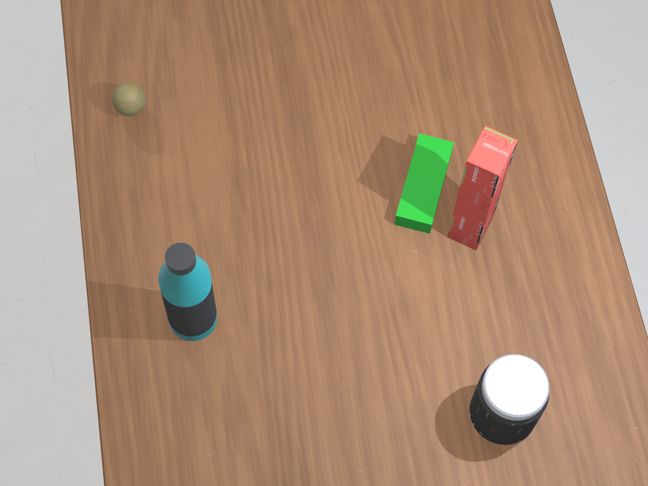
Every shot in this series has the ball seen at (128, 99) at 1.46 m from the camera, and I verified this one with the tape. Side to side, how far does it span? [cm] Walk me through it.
Distance from the camera = 146.0 cm (given)
Edges: (112, 99), (145, 99)
Apparent span = 145 - 112 = 33 px
Focal length ~ 1250 px
Actual span = distance from the camera * apparent span / focal length = 146.0 * 33 / 1250 = 3.9 cm
